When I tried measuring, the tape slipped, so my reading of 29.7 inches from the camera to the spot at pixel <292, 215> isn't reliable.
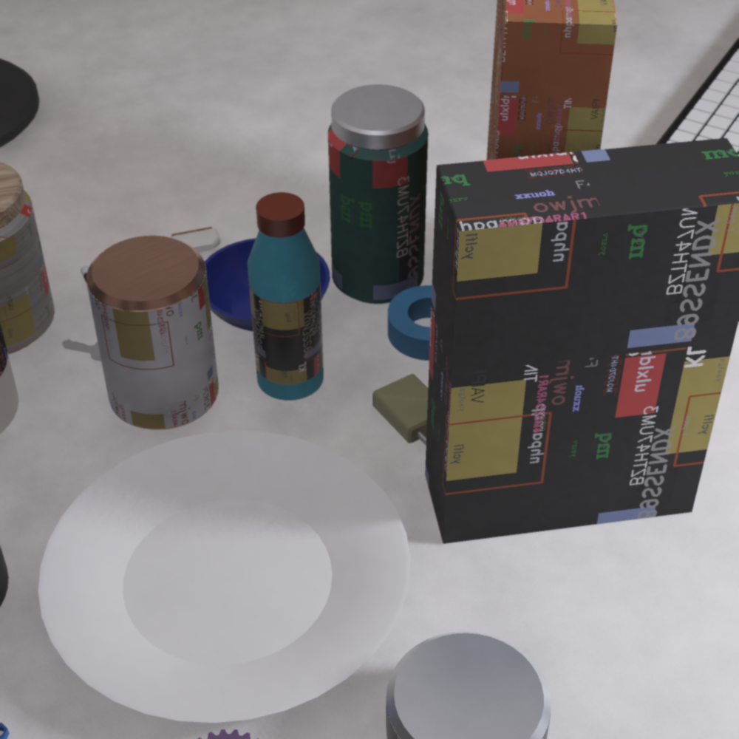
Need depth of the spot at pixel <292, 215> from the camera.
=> 31.5 inches from the camera.
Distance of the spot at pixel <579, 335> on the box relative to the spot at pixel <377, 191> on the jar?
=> That's roughly 9.5 inches.
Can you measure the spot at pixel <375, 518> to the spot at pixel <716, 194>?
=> I get 11 inches.
